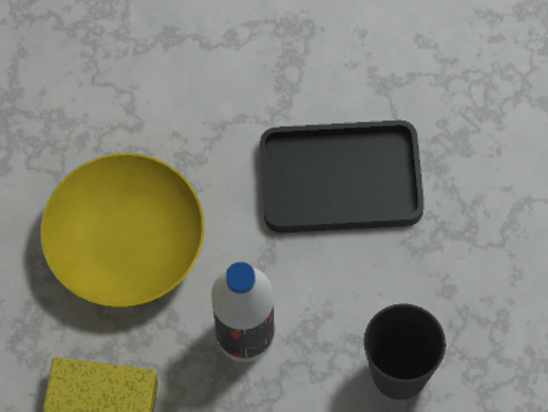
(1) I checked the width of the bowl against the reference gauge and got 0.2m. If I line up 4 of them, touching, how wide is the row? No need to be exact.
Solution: 0.8m
